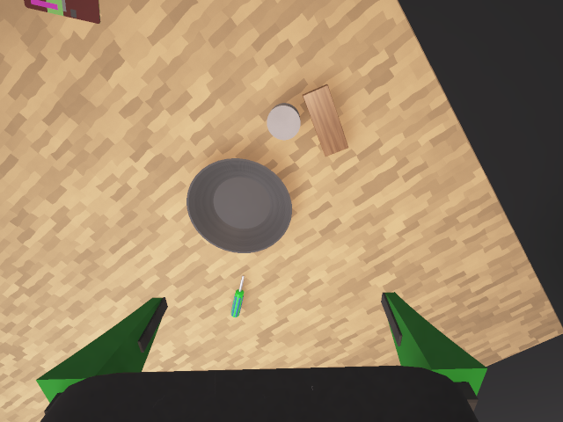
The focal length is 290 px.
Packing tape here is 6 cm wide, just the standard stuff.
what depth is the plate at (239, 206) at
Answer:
46.6 cm
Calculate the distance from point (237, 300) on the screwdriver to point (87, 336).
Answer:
33.2 cm
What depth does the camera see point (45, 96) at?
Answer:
41.3 cm
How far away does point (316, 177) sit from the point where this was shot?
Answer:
44.2 cm
